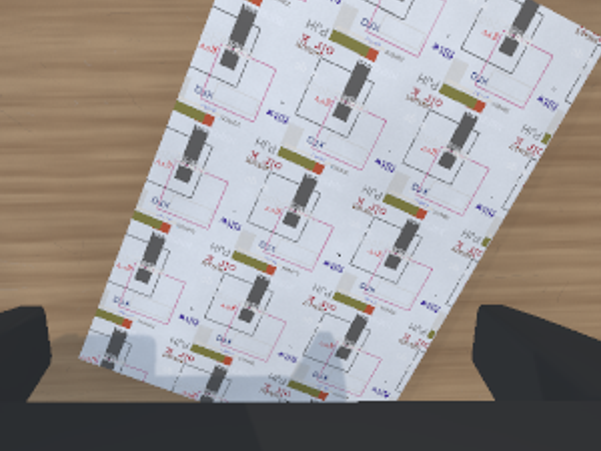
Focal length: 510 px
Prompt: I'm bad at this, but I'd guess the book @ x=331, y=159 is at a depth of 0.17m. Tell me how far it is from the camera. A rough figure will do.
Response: 0.22m.

